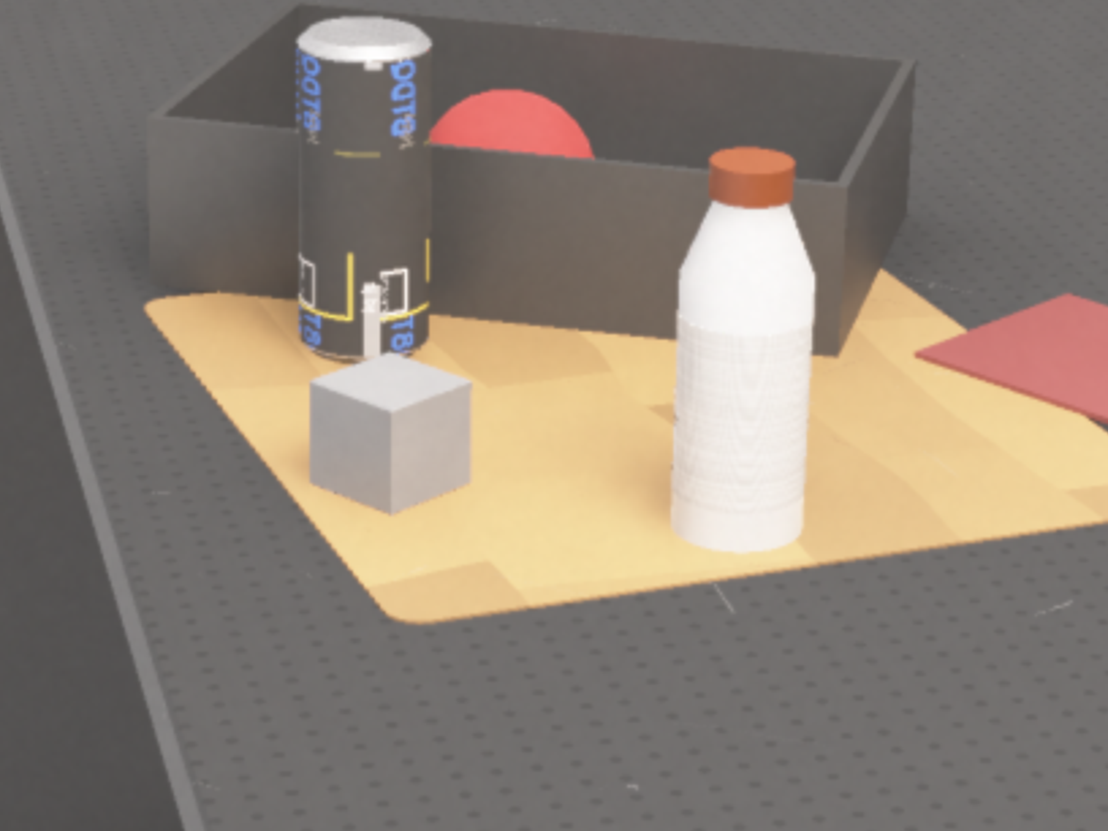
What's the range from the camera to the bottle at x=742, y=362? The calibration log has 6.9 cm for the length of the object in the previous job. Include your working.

Actual span ≈ 14.6 cm
Edges: (734, 550), (752, 151)
Span in pixels = √((752 − 734)² + (550 − 151)²) = 399 px
Focal length ≈ 3460 px
Distance from the camera = focal length × actual span ÷ span in pixels = 3460 × 14.6 ÷ 399 = 126.6 cm
